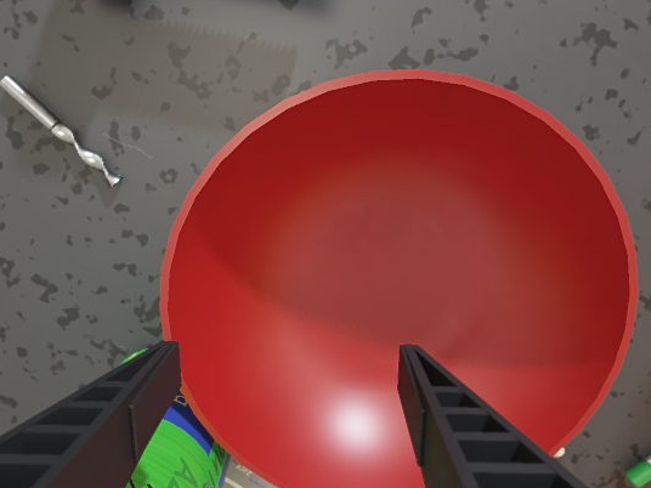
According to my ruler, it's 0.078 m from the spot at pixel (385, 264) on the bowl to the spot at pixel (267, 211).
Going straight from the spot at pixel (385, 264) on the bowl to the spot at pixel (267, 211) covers 0.078 m.
